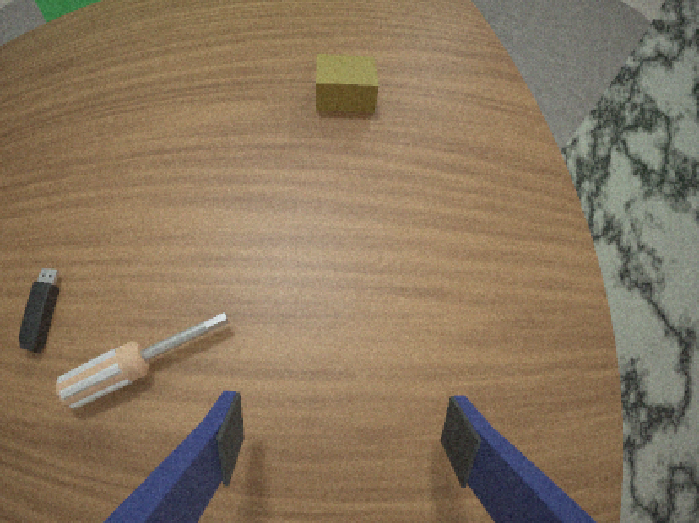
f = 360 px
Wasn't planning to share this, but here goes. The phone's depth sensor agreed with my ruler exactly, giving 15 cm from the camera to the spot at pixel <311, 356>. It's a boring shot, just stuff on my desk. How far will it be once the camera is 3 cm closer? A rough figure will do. 12 cm
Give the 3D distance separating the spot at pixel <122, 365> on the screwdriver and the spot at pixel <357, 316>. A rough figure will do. 11 cm
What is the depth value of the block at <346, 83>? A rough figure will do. 20 cm
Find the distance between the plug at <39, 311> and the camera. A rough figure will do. 13 cm
